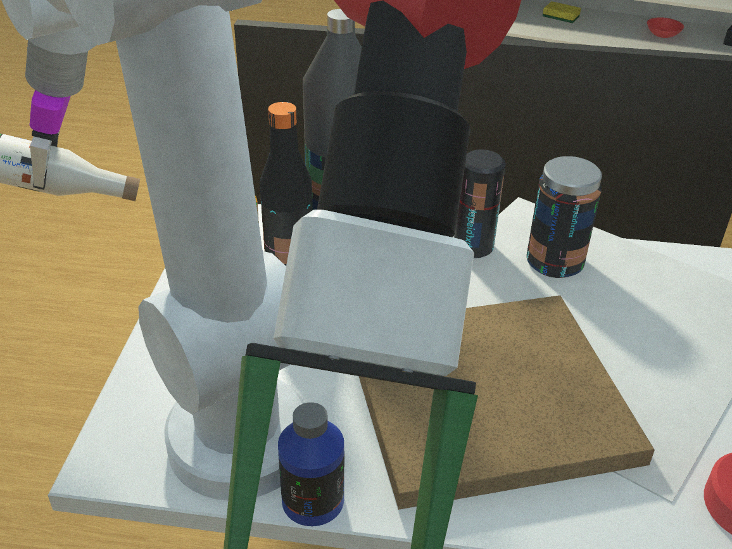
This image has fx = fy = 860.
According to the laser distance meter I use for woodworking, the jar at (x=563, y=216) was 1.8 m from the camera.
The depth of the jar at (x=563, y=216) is 1.8 m.
